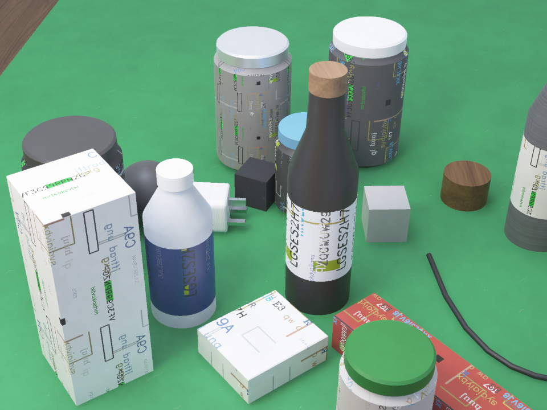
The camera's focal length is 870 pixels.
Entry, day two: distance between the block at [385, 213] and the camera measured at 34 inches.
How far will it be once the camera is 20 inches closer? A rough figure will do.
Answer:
14 inches
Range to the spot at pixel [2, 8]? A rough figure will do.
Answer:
118 inches
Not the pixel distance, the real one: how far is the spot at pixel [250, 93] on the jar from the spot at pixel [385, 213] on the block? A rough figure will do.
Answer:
8 inches
